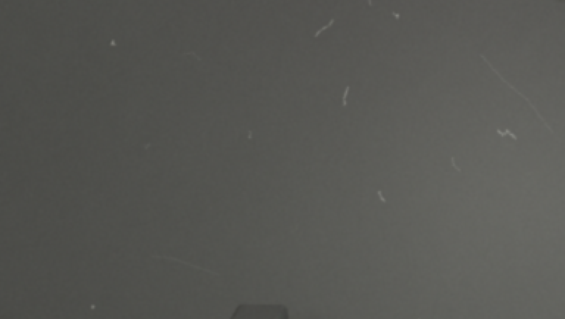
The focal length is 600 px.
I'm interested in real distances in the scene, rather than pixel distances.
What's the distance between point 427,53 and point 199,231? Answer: 3.6 inches
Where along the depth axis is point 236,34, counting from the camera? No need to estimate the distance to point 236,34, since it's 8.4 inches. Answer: 8.4 inches
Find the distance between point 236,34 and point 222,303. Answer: 3.5 inches
